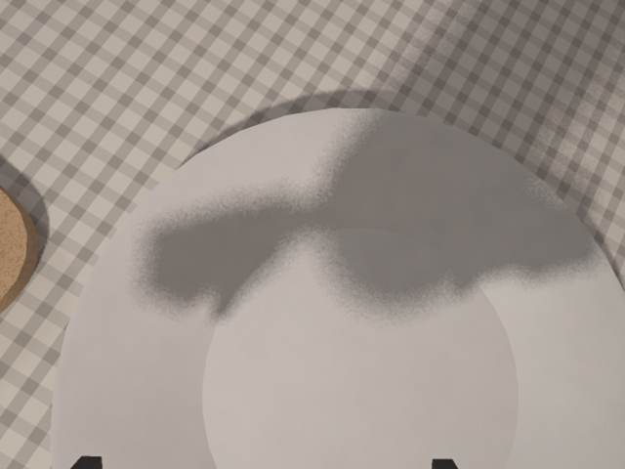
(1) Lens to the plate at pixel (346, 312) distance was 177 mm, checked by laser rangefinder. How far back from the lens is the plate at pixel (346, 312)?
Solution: 177 mm
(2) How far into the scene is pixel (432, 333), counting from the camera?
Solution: 180 mm
